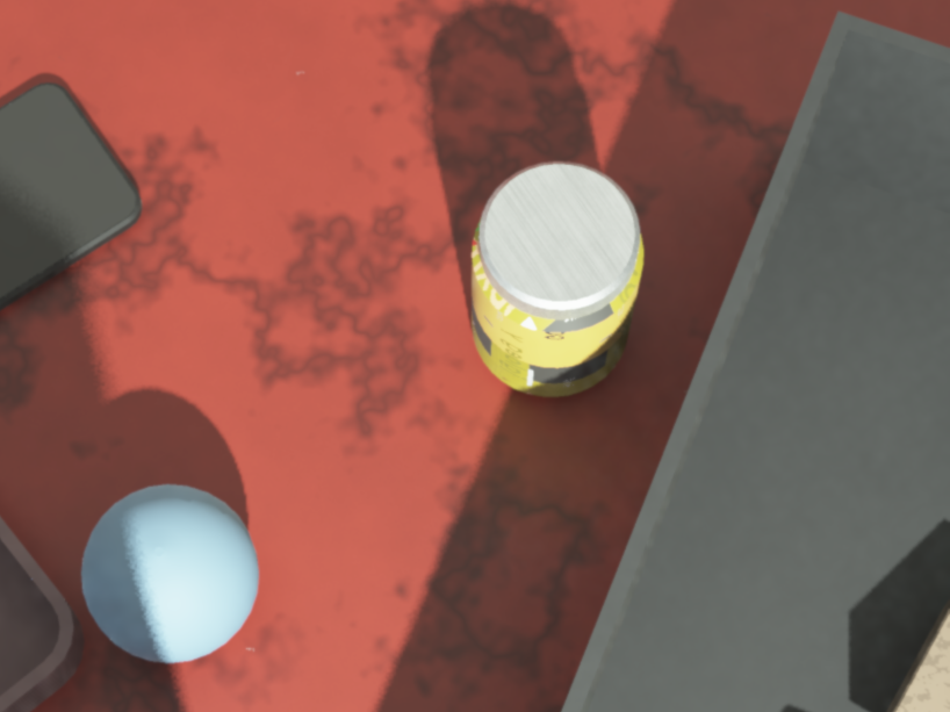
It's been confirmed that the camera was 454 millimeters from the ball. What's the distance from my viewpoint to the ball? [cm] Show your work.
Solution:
Depth = 45.4 cm (your figure)
So the depth is 45.4 cm.
